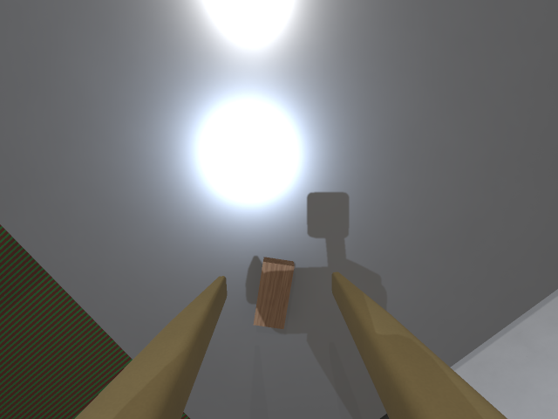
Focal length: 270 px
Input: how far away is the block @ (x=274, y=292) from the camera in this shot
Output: 276mm.
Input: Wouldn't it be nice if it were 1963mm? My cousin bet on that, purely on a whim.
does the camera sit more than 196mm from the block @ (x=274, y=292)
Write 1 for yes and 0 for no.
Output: 1
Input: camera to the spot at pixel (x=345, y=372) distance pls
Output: 305mm.
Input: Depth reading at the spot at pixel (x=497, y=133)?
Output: 273mm.
